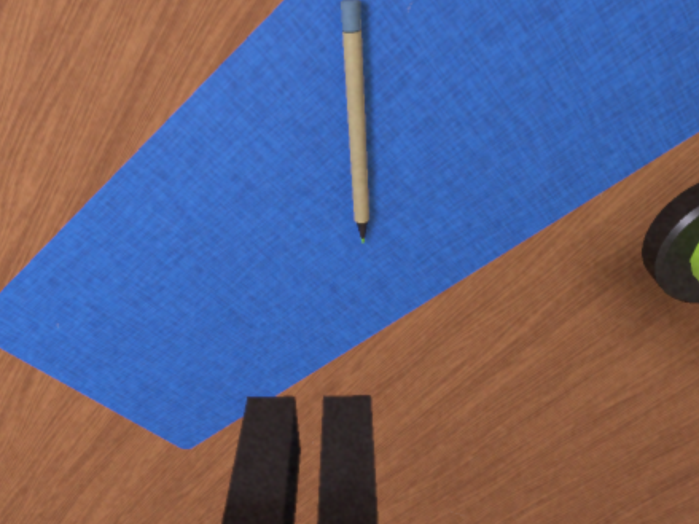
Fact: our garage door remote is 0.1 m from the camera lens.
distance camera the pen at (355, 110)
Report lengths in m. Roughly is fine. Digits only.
0.28

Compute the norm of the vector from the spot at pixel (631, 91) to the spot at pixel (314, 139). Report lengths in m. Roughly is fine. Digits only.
0.17

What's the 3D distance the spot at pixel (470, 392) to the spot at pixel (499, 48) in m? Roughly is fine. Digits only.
0.27

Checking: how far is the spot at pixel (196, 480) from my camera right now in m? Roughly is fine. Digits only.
0.5

